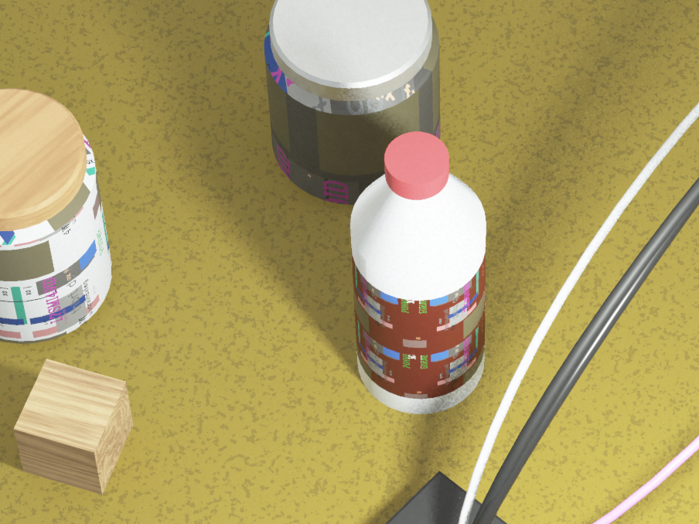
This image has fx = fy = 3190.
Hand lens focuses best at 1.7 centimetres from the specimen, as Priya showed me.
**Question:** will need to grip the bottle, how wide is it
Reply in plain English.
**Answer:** Just about 6 centimetres.

